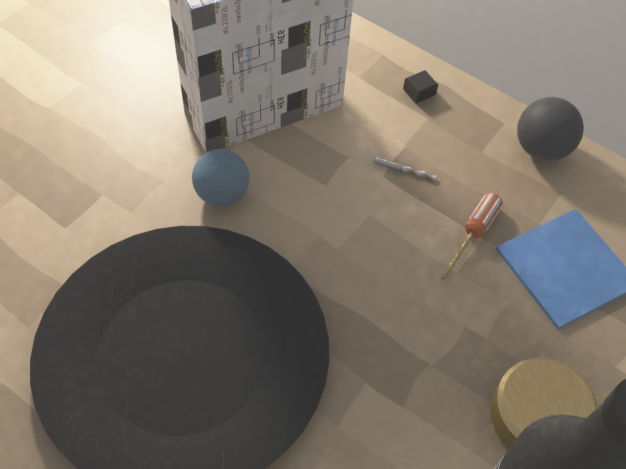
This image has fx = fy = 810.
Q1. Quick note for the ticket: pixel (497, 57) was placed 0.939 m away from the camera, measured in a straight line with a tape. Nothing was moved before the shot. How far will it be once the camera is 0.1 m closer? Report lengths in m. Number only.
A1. 0.839

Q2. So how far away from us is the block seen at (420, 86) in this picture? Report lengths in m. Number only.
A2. 0.688

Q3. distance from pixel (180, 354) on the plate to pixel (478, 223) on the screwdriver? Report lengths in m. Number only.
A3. 0.24

